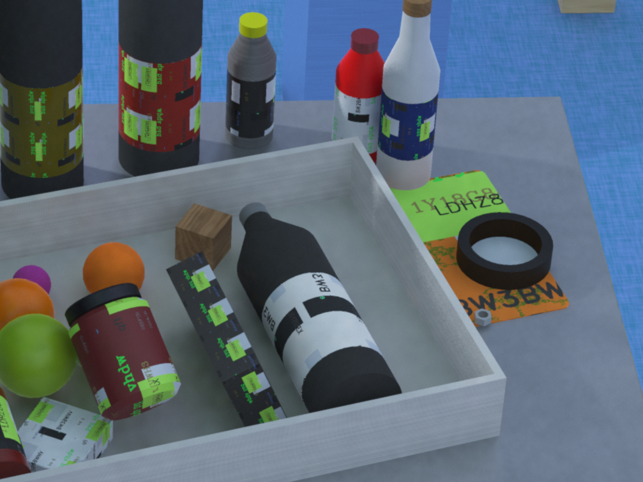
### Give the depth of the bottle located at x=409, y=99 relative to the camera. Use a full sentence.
The depth of the bottle located at x=409, y=99 is 9.3 feet.

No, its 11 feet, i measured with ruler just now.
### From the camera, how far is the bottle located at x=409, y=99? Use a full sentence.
In camera coordinates, the bottle located at x=409, y=99 has a depth of 11 feet.

